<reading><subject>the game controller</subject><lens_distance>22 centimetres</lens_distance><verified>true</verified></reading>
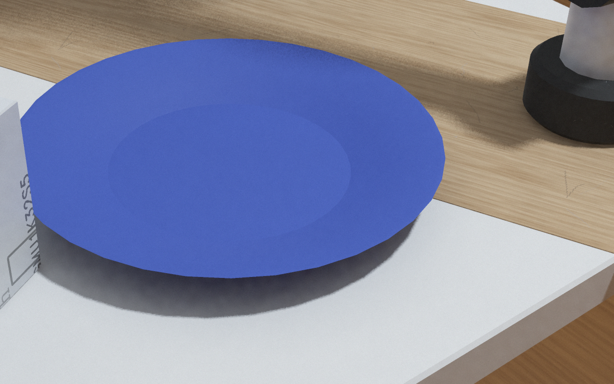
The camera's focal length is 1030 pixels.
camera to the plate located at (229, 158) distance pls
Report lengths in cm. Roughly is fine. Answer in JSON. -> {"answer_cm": 56}
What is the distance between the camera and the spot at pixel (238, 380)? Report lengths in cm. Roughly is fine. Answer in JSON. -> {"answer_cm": 43}
